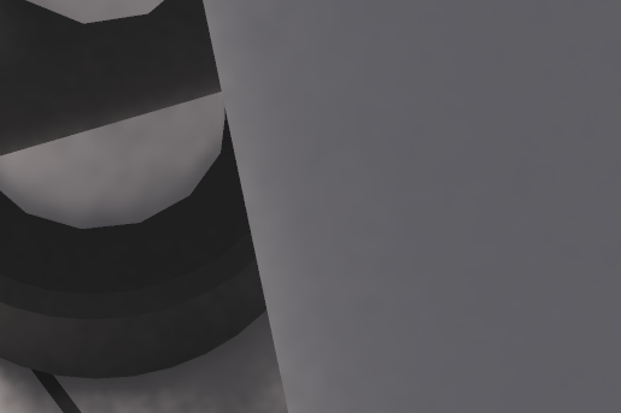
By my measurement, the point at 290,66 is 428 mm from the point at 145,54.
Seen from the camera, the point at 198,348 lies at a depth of 912 mm.
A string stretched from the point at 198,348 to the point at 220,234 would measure 40 mm.
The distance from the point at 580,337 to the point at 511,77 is 32 mm.
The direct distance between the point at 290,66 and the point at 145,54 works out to 428 mm.
